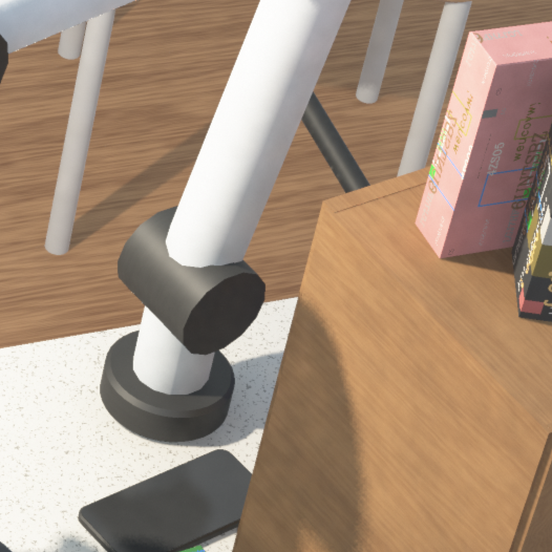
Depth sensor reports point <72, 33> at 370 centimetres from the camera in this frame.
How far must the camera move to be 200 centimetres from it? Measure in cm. 170
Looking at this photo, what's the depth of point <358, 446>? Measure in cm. 213
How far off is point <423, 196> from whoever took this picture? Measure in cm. 208
